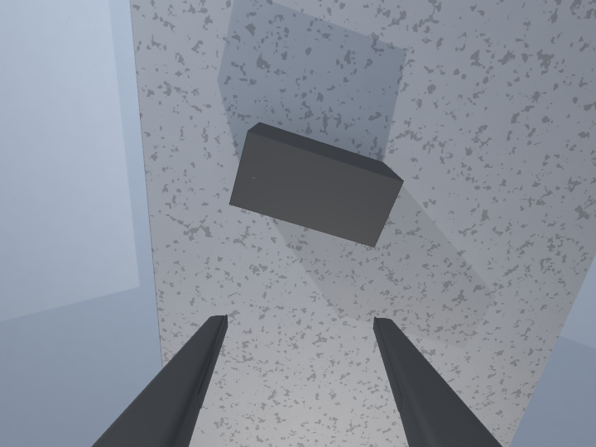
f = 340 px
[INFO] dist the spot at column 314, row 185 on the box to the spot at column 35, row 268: 1.569 meters
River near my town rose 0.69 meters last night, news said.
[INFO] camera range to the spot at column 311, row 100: 0.35 meters
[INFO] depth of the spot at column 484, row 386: 0.49 meters
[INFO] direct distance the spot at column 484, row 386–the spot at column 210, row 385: 0.398 meters
